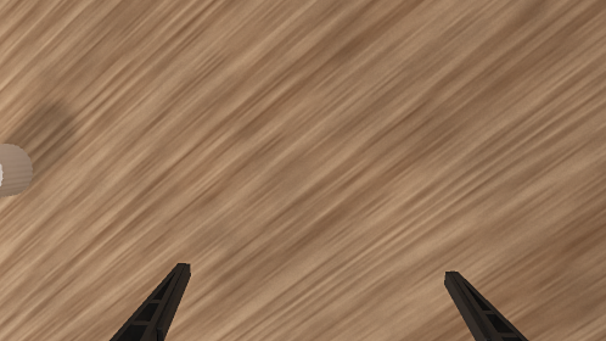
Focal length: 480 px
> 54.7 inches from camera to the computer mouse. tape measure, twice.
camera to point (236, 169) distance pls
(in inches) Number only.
10.9
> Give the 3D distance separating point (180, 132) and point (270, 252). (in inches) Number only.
3.5
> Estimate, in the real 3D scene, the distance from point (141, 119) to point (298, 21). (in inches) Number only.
4.3
